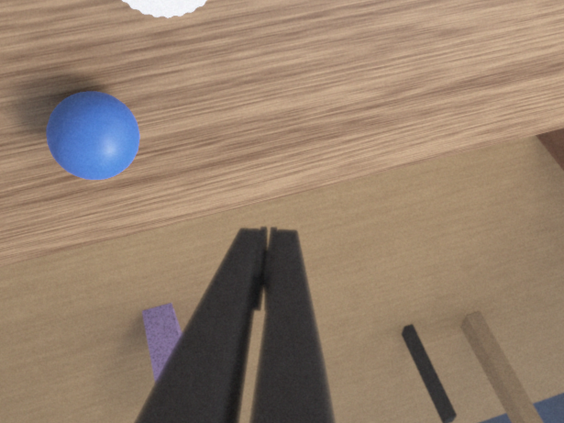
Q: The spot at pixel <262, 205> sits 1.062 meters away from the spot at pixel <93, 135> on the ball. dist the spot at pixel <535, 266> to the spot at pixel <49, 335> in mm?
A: 1558
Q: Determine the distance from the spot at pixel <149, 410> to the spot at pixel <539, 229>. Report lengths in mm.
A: 1909
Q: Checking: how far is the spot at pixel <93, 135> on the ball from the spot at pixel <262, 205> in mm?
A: 1062
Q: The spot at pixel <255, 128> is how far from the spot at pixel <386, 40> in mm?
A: 74
